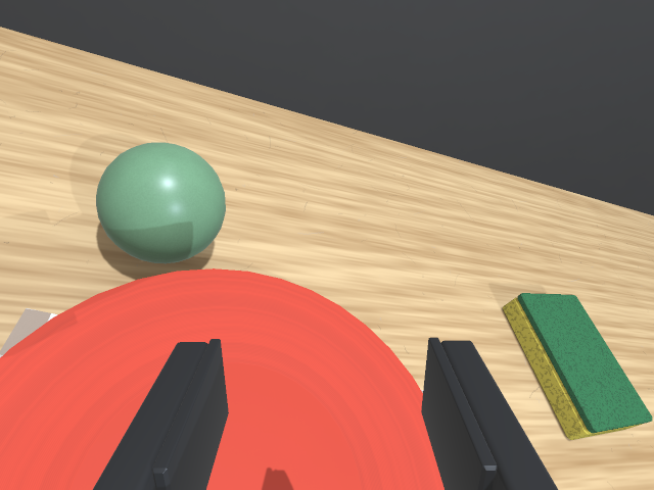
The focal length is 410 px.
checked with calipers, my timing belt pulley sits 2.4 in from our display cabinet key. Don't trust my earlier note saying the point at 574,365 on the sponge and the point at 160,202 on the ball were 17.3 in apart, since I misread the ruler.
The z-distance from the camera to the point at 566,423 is 11.1 in.
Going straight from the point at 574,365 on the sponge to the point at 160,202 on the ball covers 11.6 in.
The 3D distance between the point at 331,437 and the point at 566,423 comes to 6.9 in.
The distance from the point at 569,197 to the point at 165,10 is 21.6 in.
